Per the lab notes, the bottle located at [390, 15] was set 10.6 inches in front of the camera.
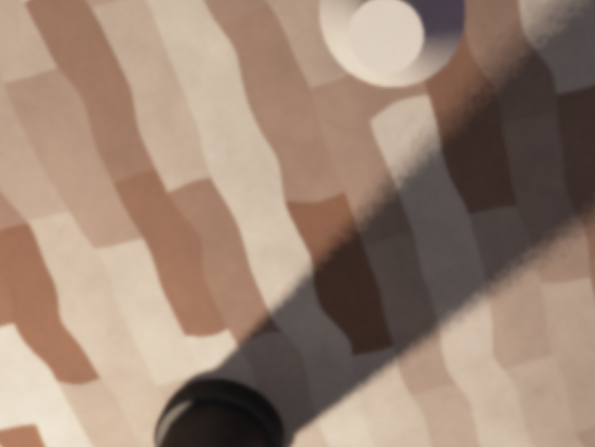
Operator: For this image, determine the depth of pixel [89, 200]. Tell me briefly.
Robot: The camera is 17.9 inches from pixel [89, 200].
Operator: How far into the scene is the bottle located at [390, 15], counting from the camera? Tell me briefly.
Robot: That's 10.6 inches.
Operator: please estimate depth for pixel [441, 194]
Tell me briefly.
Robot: 16.6 inches from the camera.
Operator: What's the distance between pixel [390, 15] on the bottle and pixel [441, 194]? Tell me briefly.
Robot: It comes to 6.6 inches.
